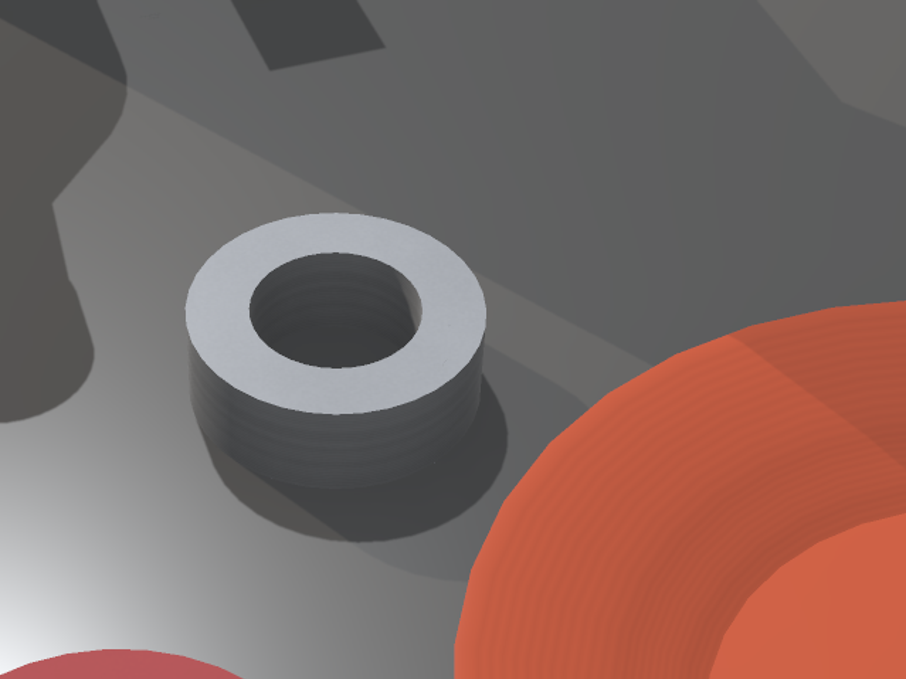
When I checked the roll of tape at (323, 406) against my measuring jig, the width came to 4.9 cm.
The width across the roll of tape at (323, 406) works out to 4.9 cm.
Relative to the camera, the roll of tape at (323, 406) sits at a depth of 36.5 cm.
